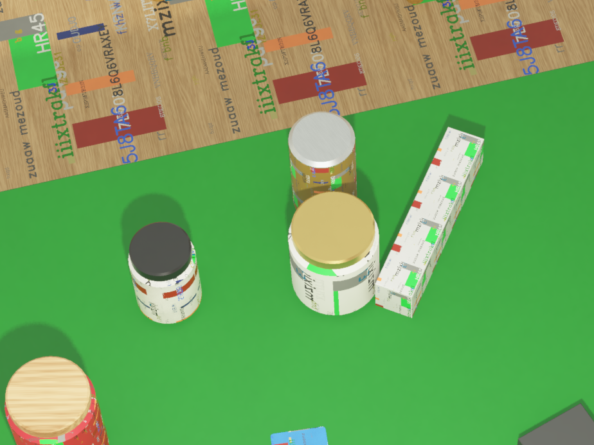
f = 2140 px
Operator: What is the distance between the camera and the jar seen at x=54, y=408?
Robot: 2 m.
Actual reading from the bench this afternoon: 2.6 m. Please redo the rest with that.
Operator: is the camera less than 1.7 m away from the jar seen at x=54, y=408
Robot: No.
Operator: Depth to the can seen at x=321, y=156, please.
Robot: 2.8 m.
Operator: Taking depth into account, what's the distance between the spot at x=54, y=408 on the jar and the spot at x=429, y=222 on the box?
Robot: 0.6 m.
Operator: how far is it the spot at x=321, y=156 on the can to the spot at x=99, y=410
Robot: 0.4 m.
